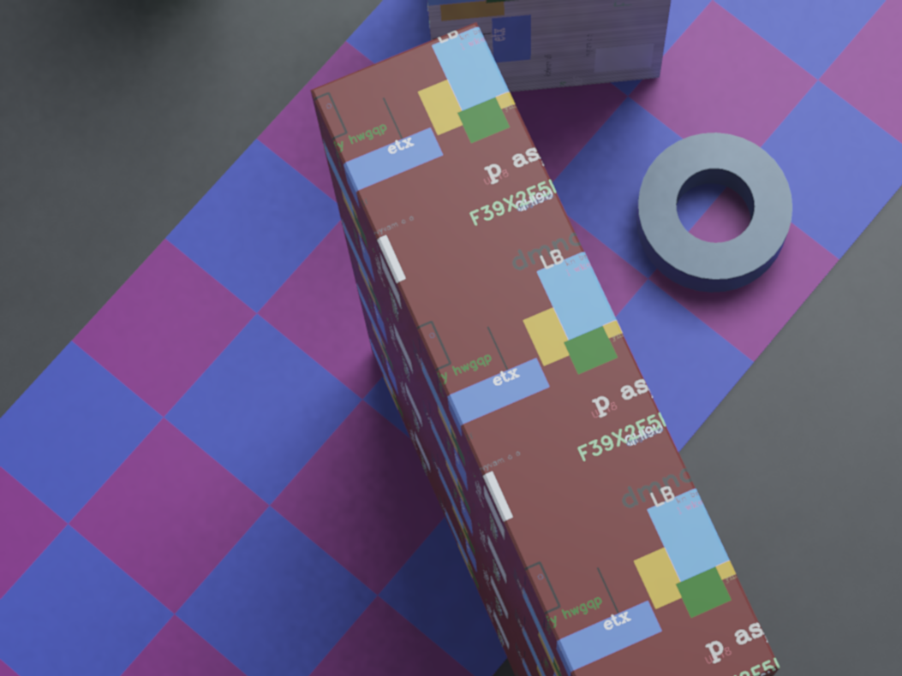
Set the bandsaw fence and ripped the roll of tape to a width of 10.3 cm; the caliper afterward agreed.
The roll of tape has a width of 10.3 cm.
